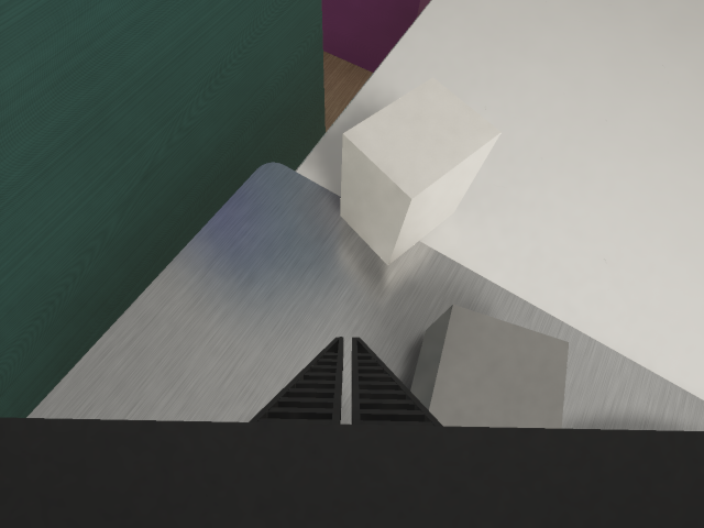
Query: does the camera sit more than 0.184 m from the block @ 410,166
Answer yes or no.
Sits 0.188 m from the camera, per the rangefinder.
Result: yes
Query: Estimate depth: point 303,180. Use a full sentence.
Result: Point 303,180 has a depth from the camera of 0.285 m.
